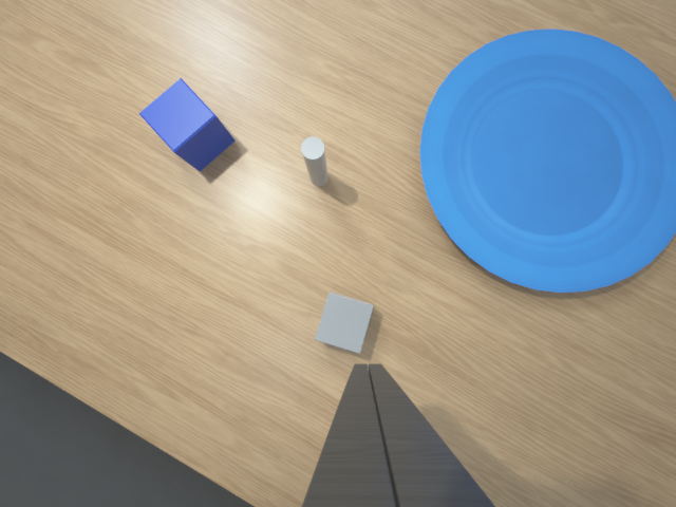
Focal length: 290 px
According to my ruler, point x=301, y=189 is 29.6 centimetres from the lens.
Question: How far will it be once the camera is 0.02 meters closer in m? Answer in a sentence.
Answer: That would be 0.276 meters.

